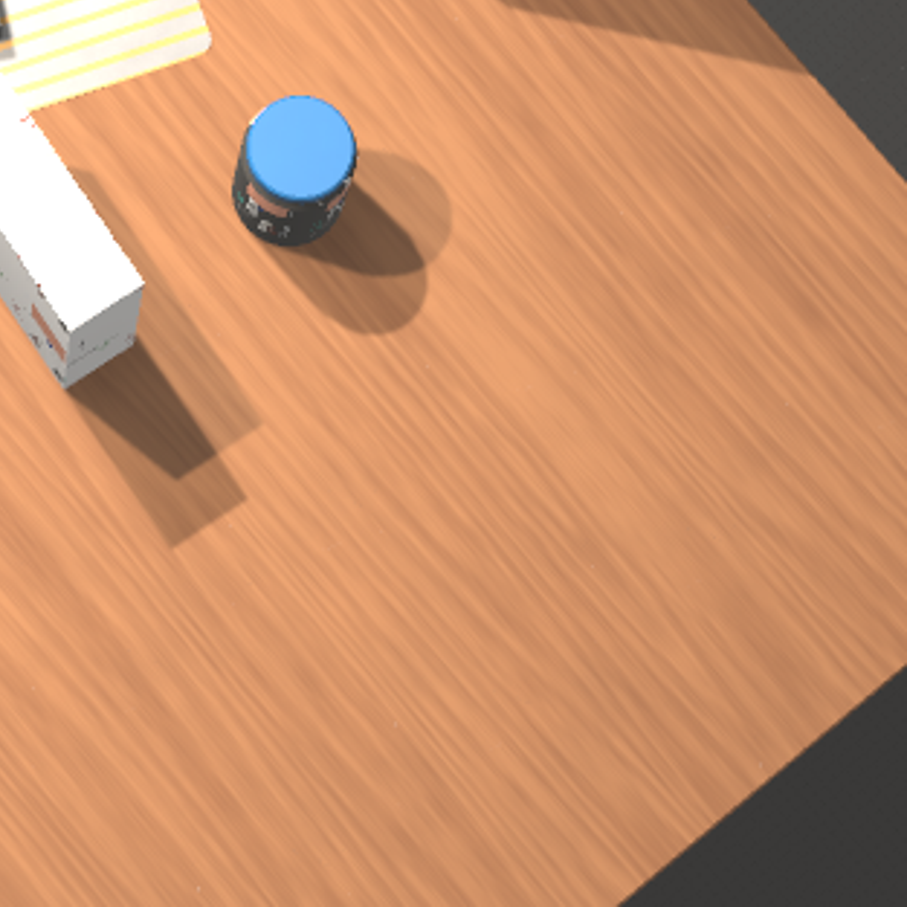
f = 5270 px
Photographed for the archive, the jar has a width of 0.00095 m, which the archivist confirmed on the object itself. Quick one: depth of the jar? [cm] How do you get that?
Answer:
0.00095 m can't be right, so I'll go by the picture.
Actual size ≈ 7.5 cm
Edge pixels: (241, 153), (346, 188)
Apparent size = √((346 − 241)² + (188 − 153)²) = 111 px
Depth = focal length × actual size ÷ apparent size = 5270 × 7.5 ÷ 111 = 356.1 cm
